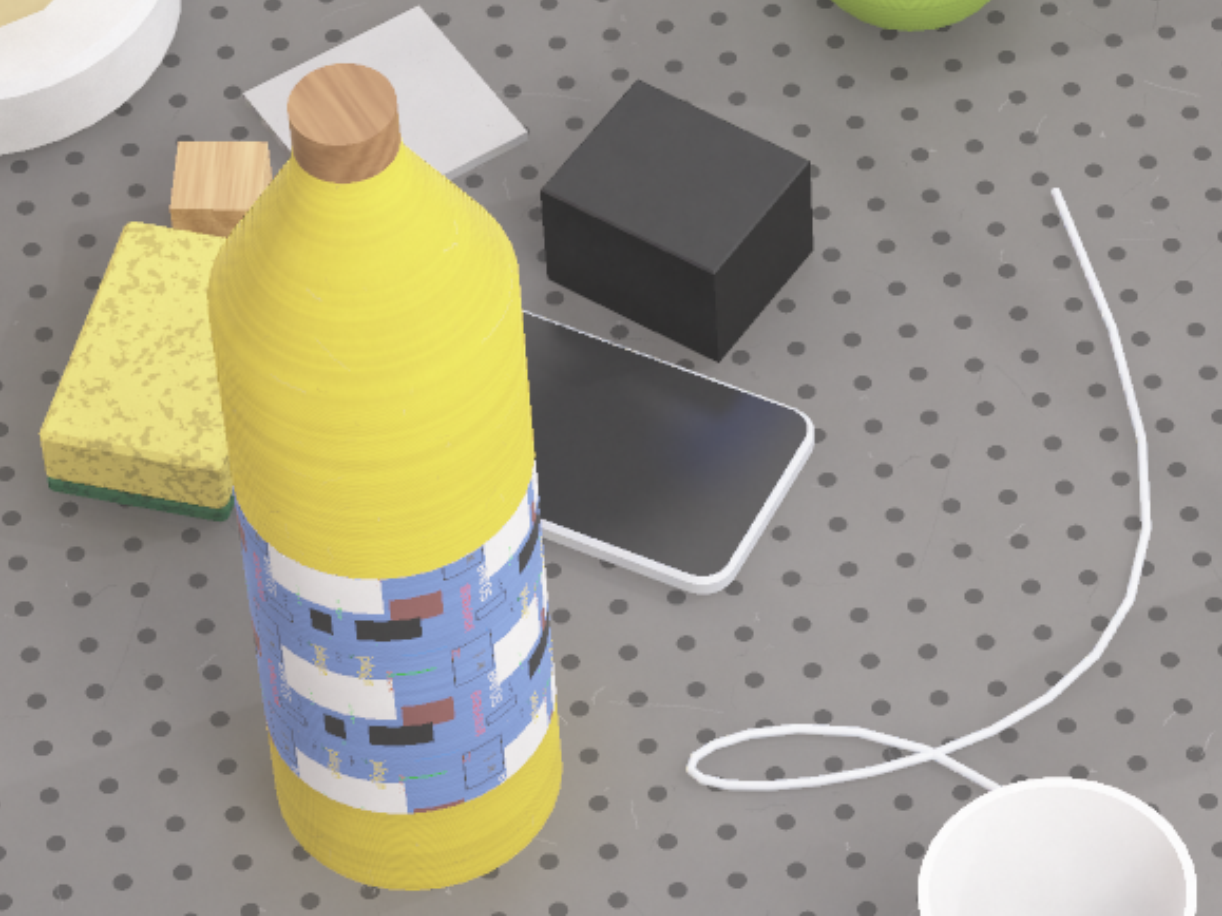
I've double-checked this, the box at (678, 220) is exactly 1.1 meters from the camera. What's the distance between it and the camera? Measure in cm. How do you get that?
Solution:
Distance from the camera ≈ 110.0 cm (as stated)
There's nothing to calculate: the depth is 110.0 cm.
